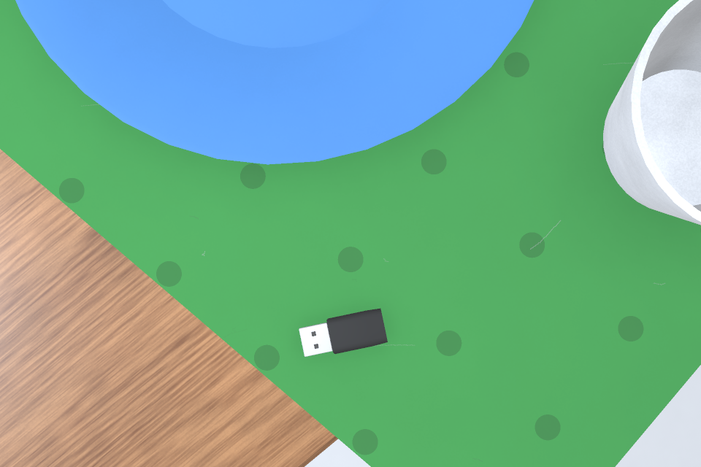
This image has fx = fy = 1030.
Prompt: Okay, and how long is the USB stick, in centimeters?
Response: about 3.5 cm

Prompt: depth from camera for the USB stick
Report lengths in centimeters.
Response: about 42.7 cm

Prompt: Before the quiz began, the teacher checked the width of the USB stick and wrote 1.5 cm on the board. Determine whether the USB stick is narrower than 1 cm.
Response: no

